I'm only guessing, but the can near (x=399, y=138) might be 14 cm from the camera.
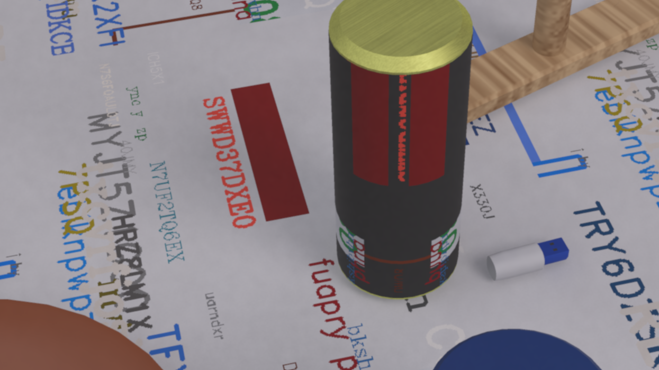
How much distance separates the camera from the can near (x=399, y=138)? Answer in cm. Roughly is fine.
47 cm

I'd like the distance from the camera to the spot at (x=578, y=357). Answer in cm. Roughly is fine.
40 cm

